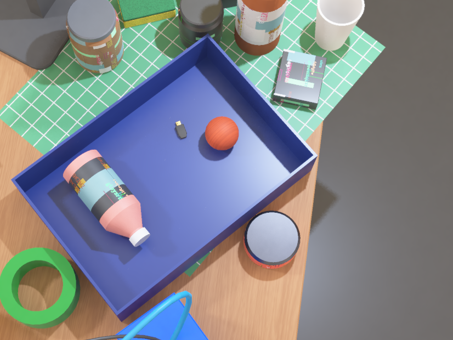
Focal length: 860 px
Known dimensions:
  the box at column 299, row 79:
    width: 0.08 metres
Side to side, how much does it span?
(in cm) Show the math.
Actual size ≈ 8.0 cm (your figure)
Answer: 8.0 cm
